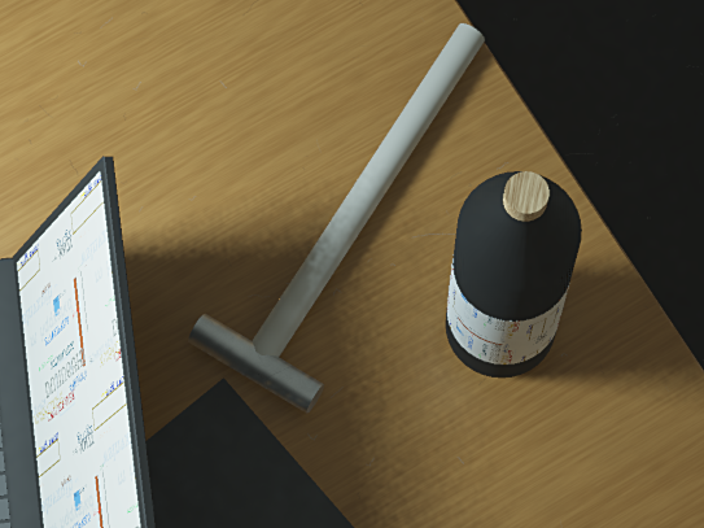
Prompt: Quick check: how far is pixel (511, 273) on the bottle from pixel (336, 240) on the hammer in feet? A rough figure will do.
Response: 1 foot.

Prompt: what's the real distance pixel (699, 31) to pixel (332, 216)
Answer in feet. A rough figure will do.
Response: 3 feet.

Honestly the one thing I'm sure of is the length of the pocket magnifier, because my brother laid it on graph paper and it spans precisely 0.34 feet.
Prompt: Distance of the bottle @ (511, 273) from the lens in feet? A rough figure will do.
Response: 6 feet.

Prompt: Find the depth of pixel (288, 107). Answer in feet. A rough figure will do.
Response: 7 feet.

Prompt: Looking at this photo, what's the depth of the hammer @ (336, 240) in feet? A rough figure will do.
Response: 6 feet.

